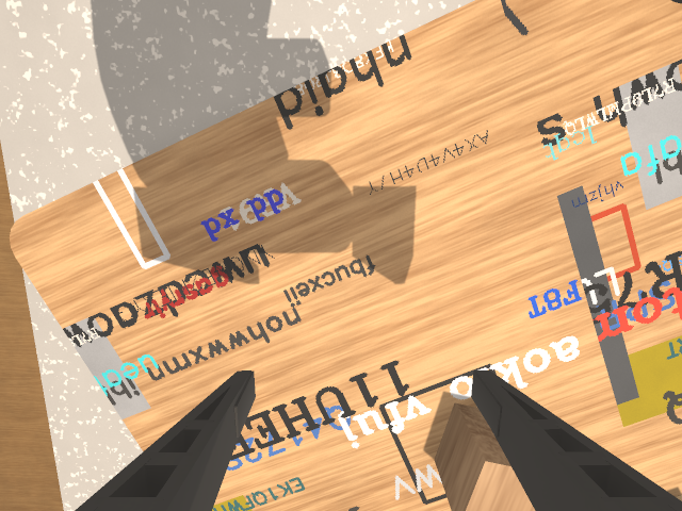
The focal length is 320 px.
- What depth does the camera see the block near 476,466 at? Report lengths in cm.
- 16.1 centimetres
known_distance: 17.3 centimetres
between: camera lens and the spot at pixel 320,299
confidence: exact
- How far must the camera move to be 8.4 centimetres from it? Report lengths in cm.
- 8.9 centimetres
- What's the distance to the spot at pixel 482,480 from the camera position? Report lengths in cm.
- 14.8 centimetres
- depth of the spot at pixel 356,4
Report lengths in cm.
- 14.6 centimetres
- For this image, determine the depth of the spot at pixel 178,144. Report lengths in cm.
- 15.6 centimetres
